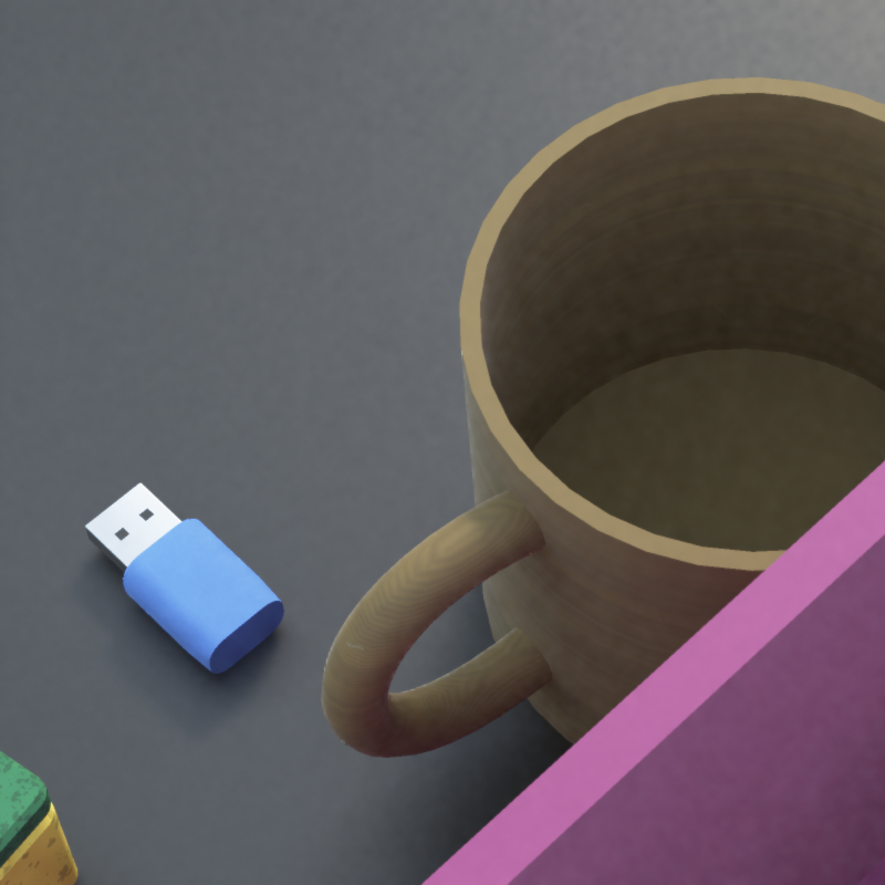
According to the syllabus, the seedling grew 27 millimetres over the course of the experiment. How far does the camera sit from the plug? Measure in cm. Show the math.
Physical size ≈ 1.7 cm
Edges: (146, 612), (217, 539)
Apparent size = √((217 - 146)² + (612 - 539)²) = 102 px
Focal length ≈ 3110 px
Depth = focal length × physical size / apparent size = 3110 × 1.7 / 102 = 51.8 cm
